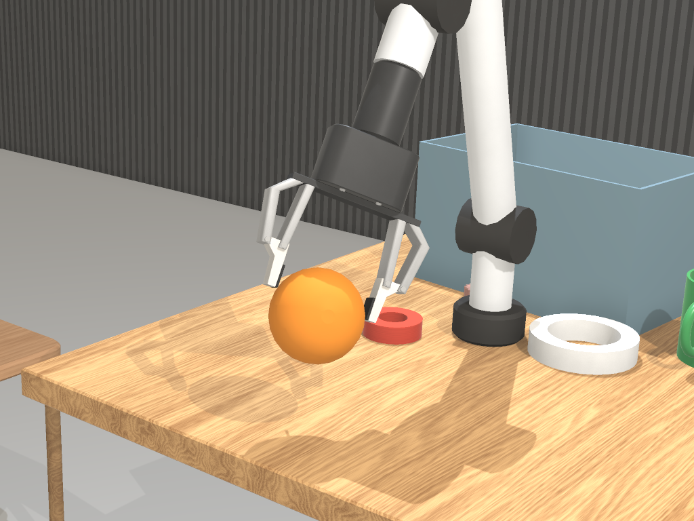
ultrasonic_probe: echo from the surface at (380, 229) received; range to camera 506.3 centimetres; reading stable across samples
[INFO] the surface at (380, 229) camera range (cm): 506.3
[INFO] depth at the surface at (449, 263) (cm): 157.4
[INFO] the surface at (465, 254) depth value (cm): 155.2
